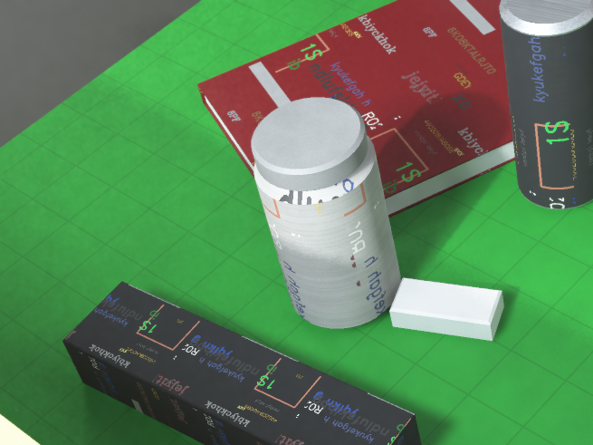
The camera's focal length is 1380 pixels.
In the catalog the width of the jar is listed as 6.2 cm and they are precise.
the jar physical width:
6.2 cm
